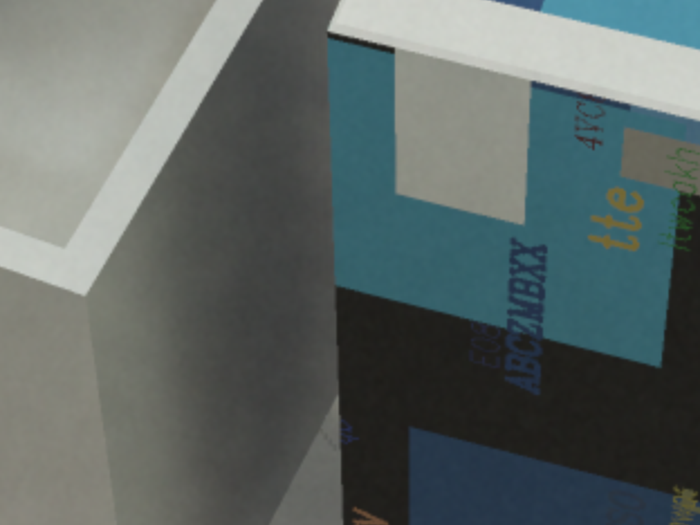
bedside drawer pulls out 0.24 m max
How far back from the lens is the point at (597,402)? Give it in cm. 41.5
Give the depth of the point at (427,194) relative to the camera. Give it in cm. 39.3
